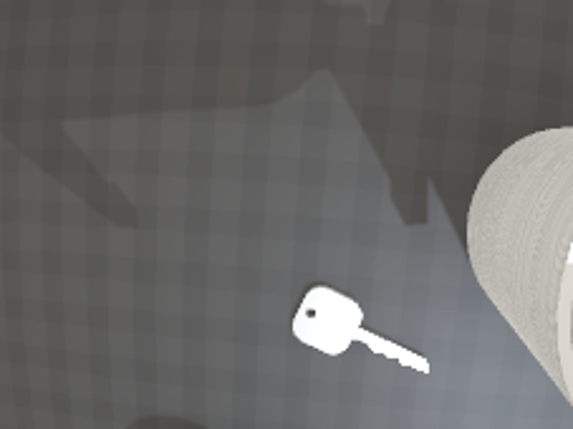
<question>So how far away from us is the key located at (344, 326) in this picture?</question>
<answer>Looks like 23 cm.</answer>
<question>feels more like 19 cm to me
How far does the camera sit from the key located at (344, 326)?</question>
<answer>That's 23 cm.</answer>
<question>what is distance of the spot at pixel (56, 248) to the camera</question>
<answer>Looks like 25 cm.</answer>
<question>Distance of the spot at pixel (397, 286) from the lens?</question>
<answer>Roughly 23 cm.</answer>
